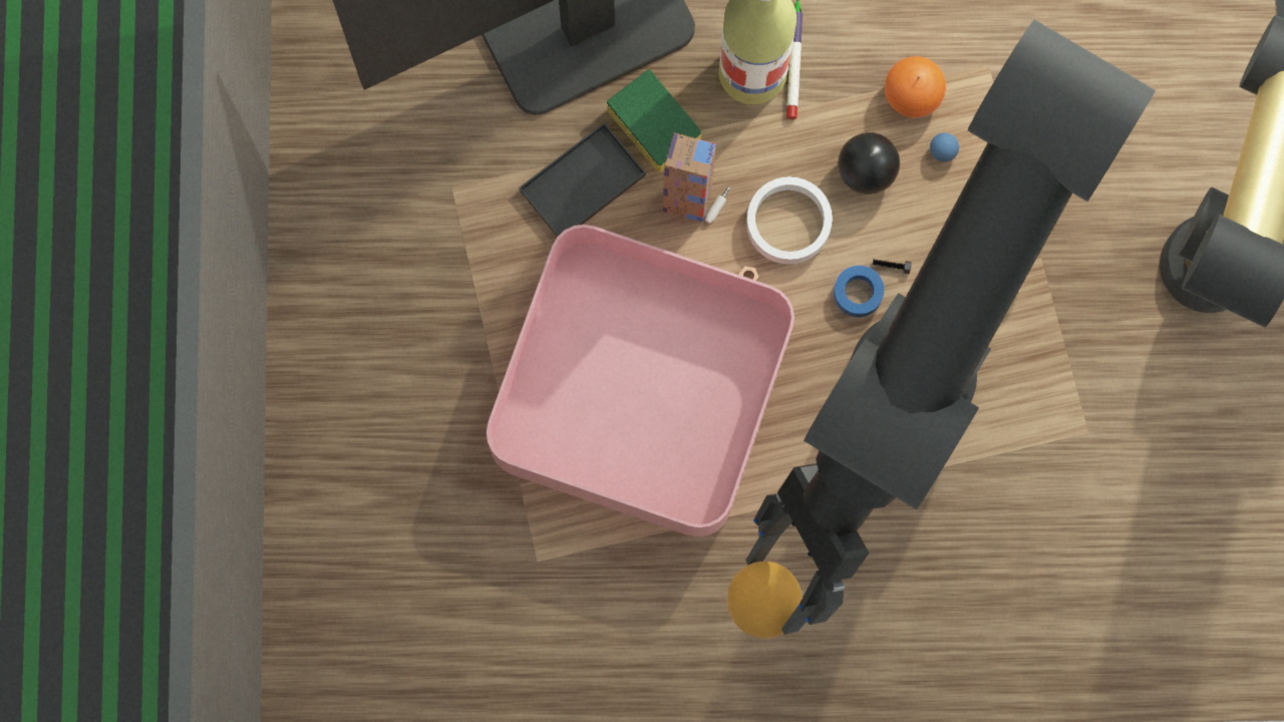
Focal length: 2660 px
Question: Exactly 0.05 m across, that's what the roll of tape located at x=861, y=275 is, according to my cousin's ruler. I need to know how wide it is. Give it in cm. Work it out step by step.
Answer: Actual size: about 5.0 cm (from the question)
No estimate is needed, so the answer is 5.0 cm.
